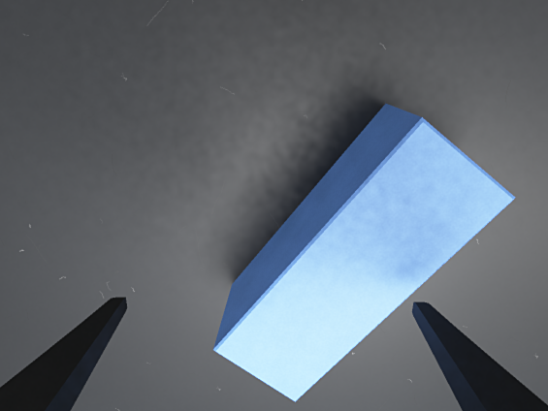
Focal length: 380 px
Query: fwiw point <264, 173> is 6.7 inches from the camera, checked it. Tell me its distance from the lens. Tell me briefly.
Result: Along the camera's viewing axis, point <264, 173> is 6.7 inches out.
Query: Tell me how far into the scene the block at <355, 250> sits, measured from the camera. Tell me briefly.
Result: The block at <355, 250> sits 5 inches from the camera.
